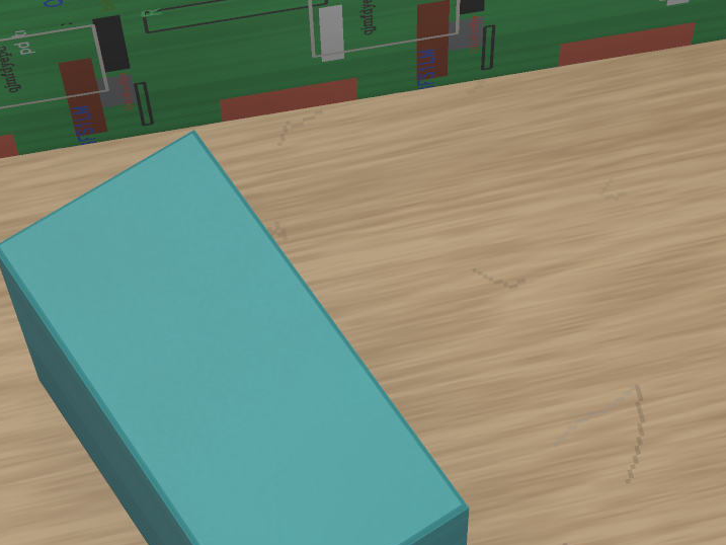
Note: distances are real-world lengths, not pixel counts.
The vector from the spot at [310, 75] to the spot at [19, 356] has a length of 7 centimetres.
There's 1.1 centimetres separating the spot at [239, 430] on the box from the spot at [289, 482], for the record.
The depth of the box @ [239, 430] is 35.8 centimetres.
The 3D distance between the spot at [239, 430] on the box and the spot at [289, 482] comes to 1.1 centimetres.
